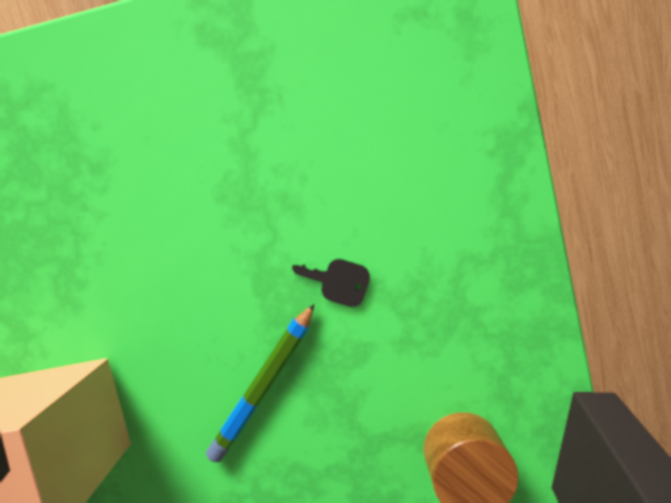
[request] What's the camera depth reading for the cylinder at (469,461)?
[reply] 266 mm.
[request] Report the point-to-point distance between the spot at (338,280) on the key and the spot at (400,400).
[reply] 77 mm.
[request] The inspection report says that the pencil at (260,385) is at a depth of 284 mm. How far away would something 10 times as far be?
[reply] 2840 mm.
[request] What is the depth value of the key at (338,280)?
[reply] 282 mm.
